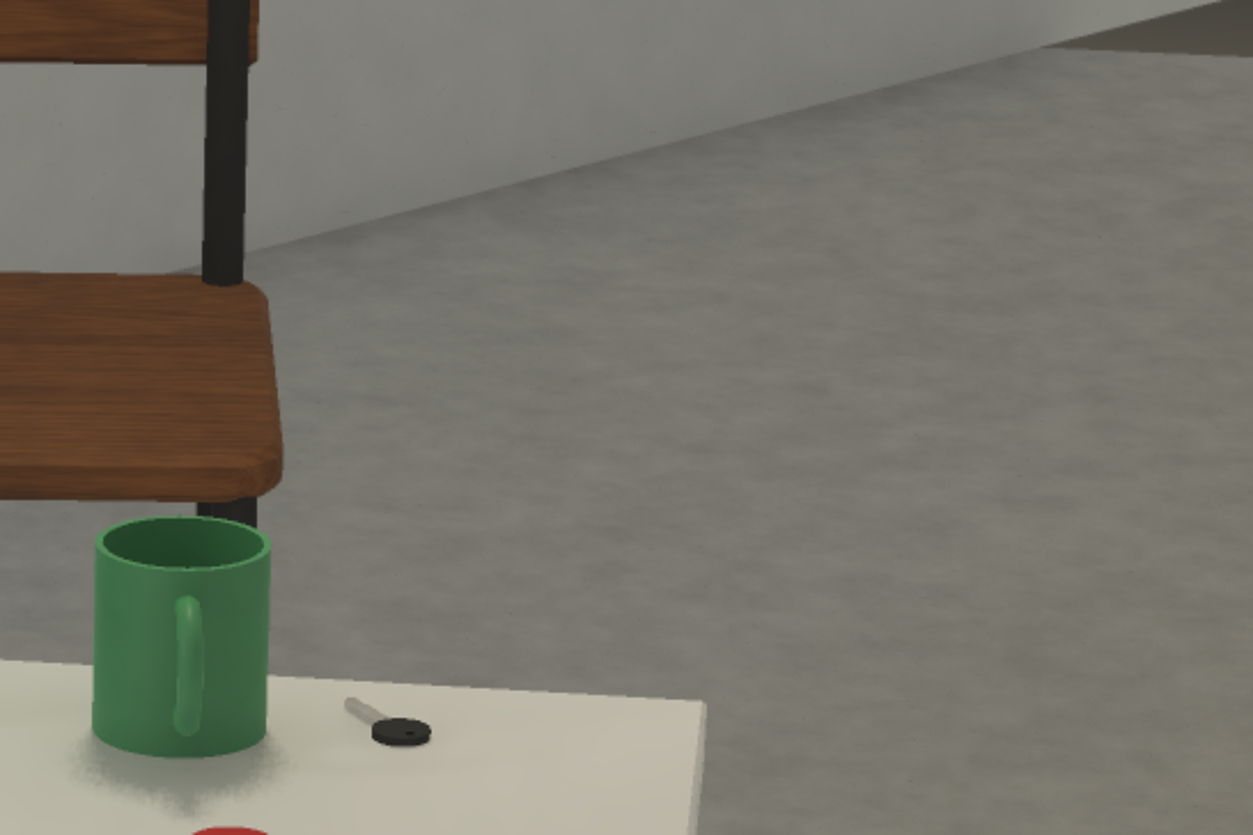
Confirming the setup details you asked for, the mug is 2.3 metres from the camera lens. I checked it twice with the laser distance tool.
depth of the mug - 2.3 metres
